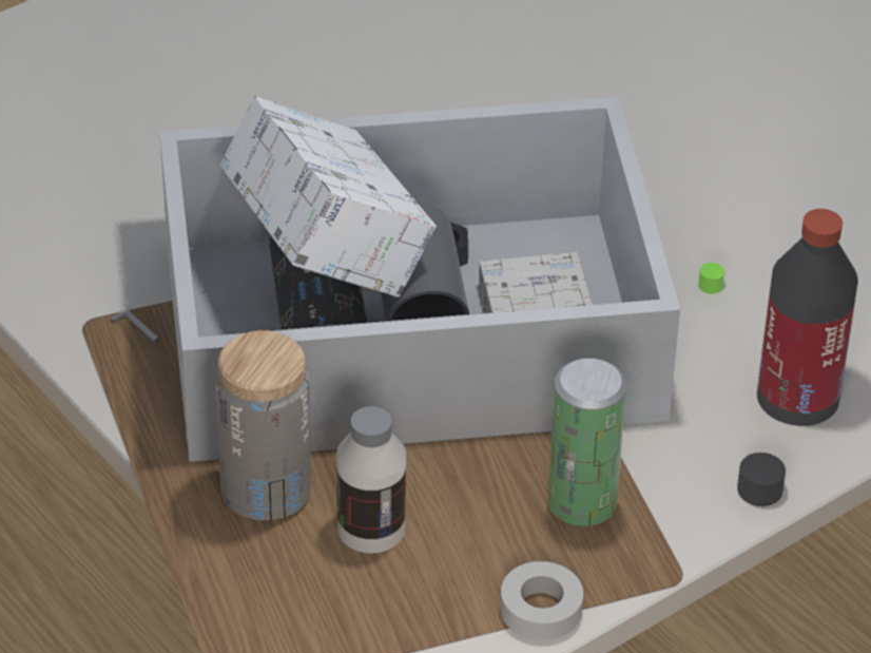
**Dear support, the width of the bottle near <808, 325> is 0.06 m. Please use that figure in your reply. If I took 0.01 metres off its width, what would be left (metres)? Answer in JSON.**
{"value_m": 0.05}

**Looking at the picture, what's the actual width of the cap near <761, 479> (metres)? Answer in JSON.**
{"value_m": 0.03}

